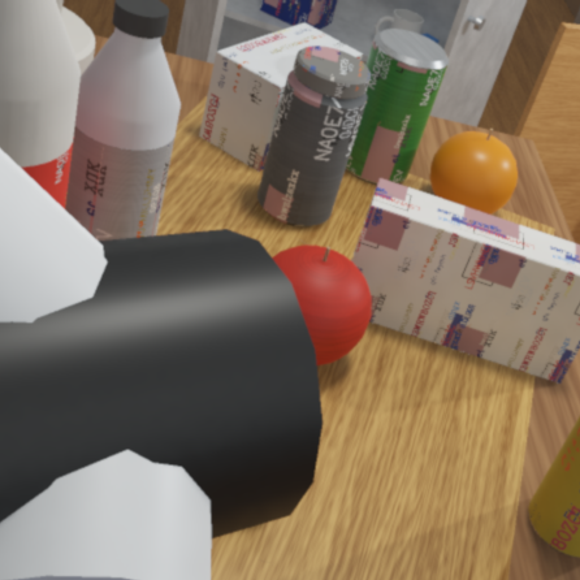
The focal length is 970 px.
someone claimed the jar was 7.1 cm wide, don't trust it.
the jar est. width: 6 cm
